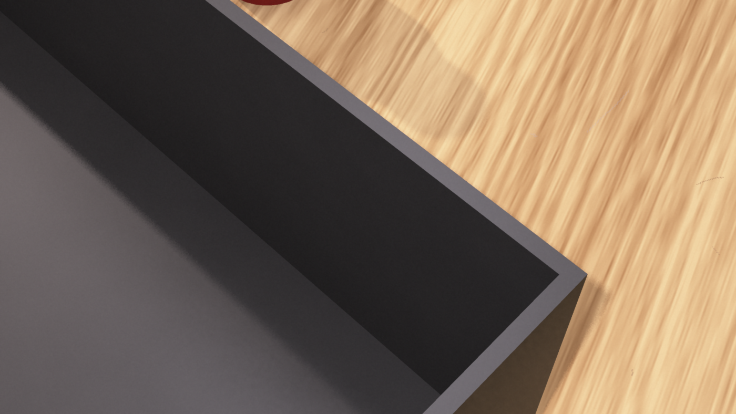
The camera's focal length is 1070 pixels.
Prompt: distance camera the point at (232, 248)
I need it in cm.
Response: 38.4 centimetres, roughly.

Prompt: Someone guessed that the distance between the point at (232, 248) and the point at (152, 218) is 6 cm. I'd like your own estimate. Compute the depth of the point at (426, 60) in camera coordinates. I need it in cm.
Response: Maybe 43.5 centimetres.

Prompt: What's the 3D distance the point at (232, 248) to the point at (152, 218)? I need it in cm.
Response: That's roughly 3.3 centimetres.

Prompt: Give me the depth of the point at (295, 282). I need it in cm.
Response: 37.7 centimetres from the camera.

